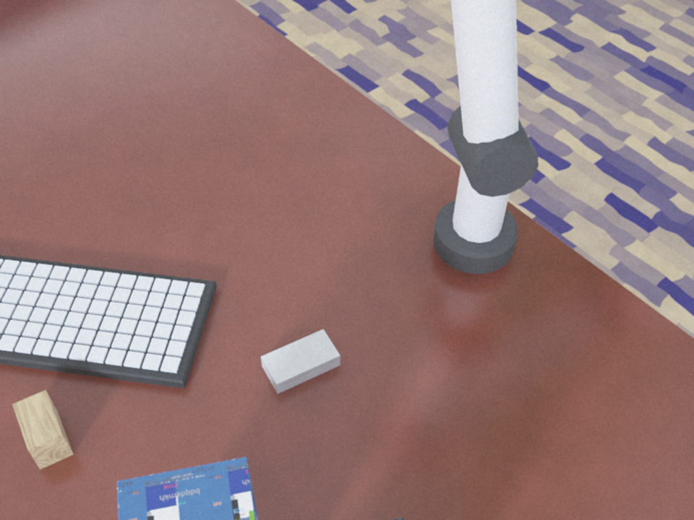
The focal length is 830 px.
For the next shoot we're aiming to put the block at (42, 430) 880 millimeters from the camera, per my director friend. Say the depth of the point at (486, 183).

825 millimeters.

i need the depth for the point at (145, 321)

871 millimeters.

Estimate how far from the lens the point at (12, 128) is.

1081 millimeters.

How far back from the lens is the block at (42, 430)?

761 millimeters.

